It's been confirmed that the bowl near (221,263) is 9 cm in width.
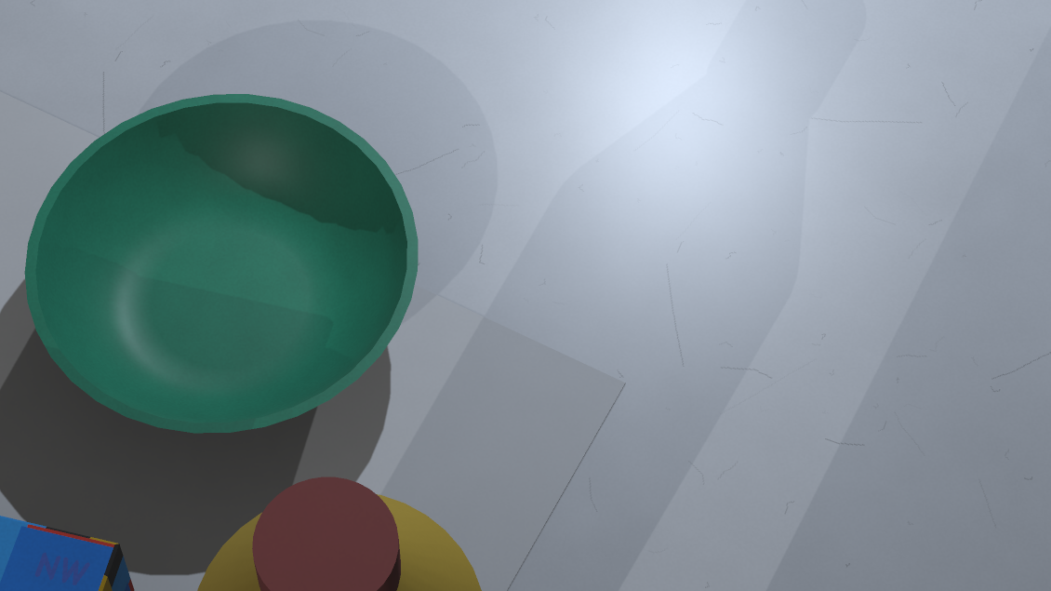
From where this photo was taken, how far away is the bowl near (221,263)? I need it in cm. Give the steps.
Real size ≈ 9.0 cm (your figure)
Edges: (26, 263), (417, 263)
Size in pixels = 417 - 26 = 391 px
Focal length ≈ 2500 px
Distance = focal length · real size / size in pixels = 2500 · 9.0 / 391 = 57.5 cm
